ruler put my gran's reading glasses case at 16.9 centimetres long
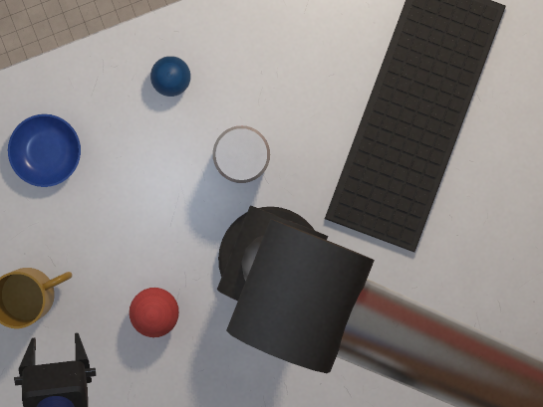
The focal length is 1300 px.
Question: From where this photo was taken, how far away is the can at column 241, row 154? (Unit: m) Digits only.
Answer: 1.66

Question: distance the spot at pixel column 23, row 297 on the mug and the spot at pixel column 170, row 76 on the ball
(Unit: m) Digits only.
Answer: 0.36

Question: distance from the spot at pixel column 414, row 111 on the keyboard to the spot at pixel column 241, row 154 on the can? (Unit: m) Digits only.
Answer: 0.26

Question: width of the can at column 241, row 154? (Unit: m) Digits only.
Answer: 0.07

